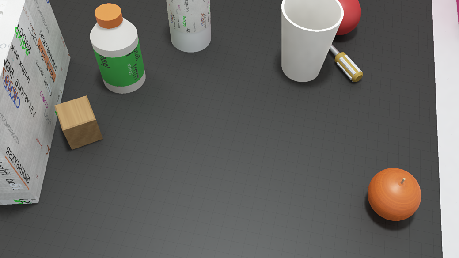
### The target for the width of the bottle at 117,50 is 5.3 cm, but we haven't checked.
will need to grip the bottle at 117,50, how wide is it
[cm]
Approx. 5.6 cm.

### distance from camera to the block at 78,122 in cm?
Approx. 55.1 cm.

